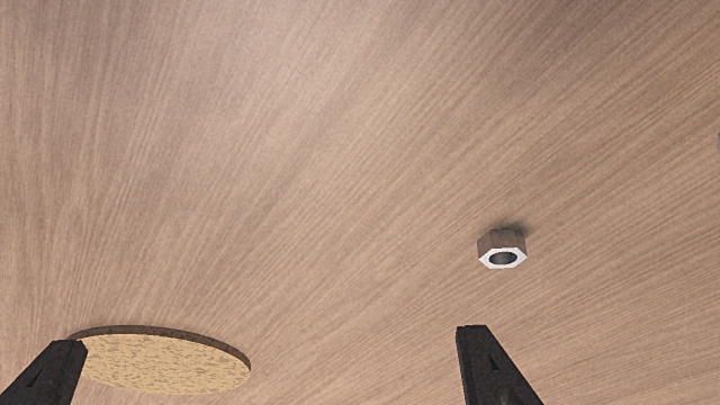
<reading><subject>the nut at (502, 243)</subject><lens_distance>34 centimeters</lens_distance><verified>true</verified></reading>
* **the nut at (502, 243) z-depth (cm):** 34
